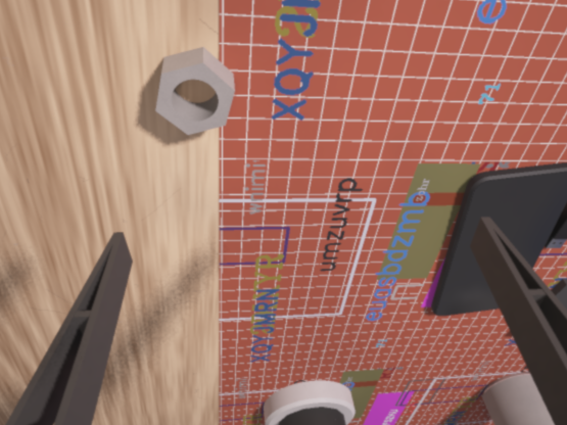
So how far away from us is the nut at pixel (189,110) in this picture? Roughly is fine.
22 cm
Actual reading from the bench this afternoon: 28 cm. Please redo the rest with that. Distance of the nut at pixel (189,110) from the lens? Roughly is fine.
28 cm
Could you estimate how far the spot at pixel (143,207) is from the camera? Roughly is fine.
34 cm
